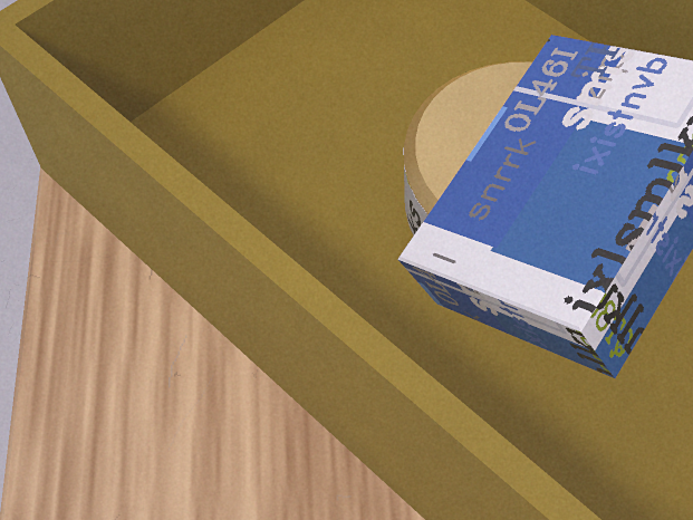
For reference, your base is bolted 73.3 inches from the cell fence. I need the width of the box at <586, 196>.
About 2.9 inches.
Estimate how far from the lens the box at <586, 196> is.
About 12.5 inches.
